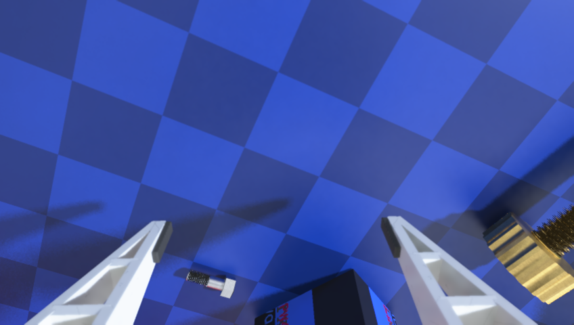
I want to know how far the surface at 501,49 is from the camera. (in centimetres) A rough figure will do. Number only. 15
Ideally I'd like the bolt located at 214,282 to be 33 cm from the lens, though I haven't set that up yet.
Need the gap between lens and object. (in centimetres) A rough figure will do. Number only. 20
